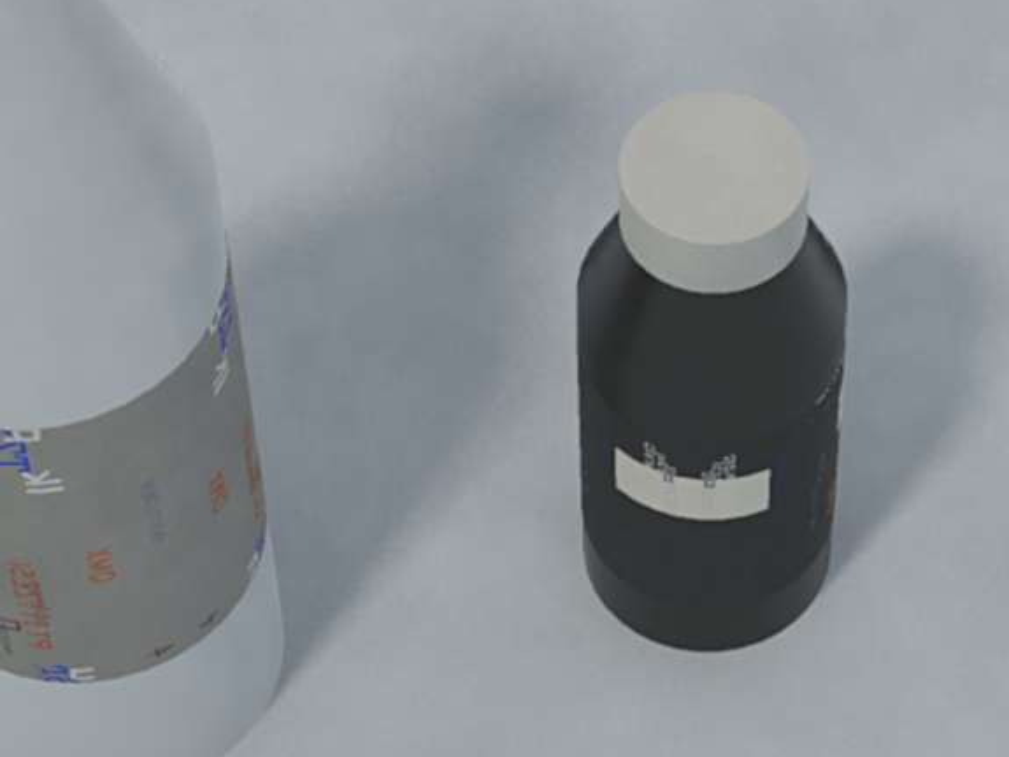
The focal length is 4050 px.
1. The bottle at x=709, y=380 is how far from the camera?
The depth is 64.7 cm.
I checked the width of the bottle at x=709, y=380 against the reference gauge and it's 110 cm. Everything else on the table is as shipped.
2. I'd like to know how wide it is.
Roughly 4.4 cm. The 110 cm figure must have the wrong number or unit.
